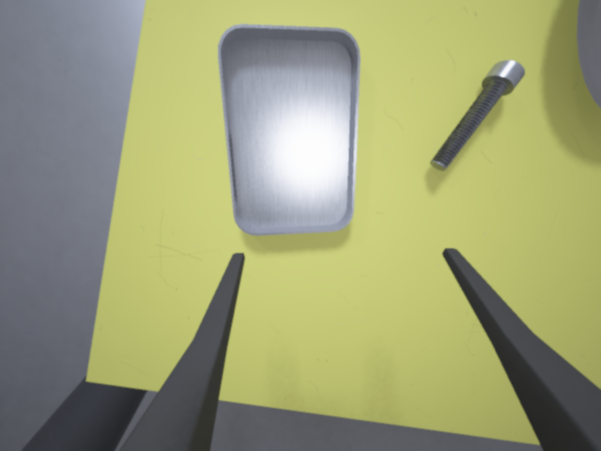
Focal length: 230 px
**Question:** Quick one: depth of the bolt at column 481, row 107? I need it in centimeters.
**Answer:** 19.8 cm

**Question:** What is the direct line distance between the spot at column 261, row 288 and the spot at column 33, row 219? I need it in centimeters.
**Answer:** 115.2 cm

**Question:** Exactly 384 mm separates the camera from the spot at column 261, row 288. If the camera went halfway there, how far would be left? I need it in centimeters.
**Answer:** 19.2 cm

